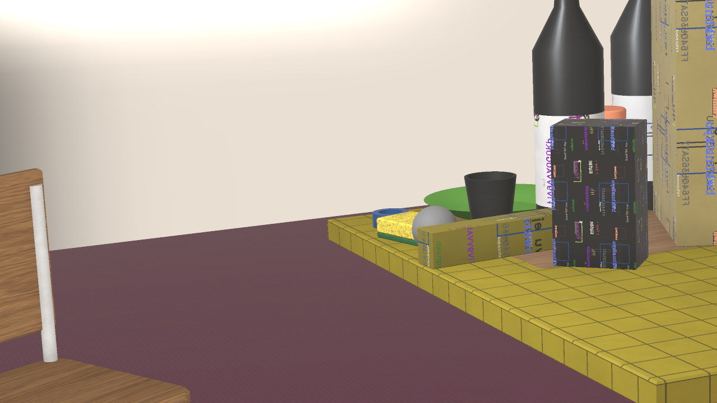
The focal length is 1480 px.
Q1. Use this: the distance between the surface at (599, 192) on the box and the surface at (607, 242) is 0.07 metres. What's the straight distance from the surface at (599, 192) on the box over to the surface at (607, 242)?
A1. 0.07 metres

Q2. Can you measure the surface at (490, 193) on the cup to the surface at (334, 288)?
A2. 4.28 metres

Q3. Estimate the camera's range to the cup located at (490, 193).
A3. 2.24 metres

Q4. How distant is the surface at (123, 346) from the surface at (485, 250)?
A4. 3.82 metres

